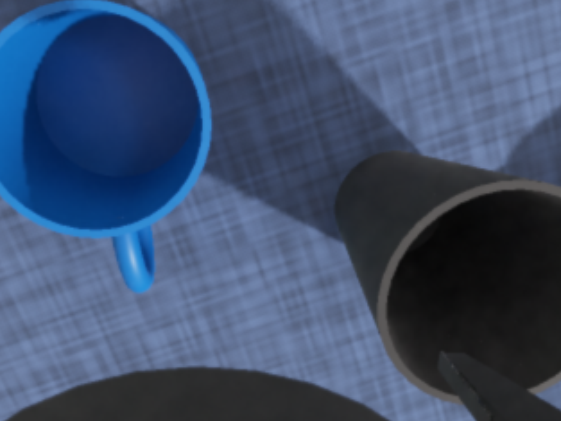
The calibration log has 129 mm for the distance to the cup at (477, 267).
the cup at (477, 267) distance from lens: 129 mm
